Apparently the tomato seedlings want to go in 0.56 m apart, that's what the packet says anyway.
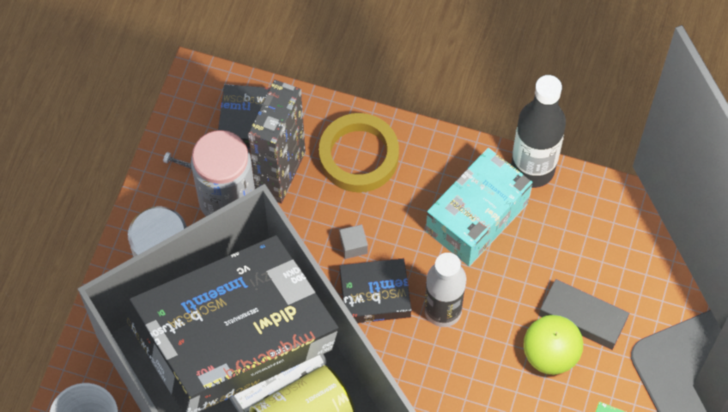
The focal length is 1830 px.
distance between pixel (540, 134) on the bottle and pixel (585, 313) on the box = 0.24 m
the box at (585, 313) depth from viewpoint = 2.33 m
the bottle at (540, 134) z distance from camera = 2.29 m
